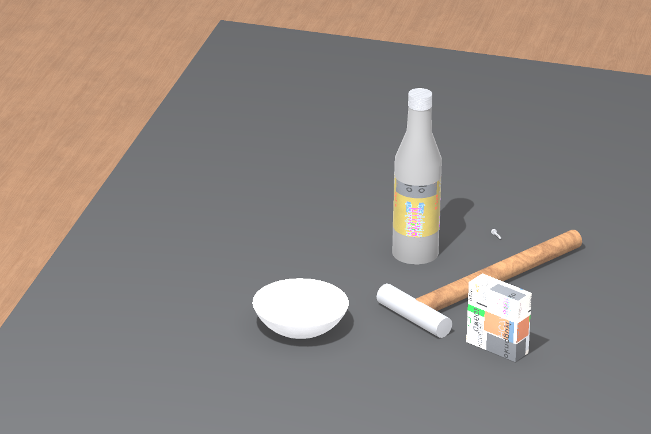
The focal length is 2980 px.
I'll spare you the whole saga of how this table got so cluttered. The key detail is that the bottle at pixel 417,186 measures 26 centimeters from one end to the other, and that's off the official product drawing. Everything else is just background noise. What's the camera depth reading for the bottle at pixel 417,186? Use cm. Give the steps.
Real size = 26.0 cm (as stated)
Edge pixels: (415, 264), (420, 88)
Apparent size = √((420 - 415)² + (264 - 88)²) = 176 px
Depth = focal length · real size / apparent size = 2980 · 26.0 / 176 = 440.2 cm
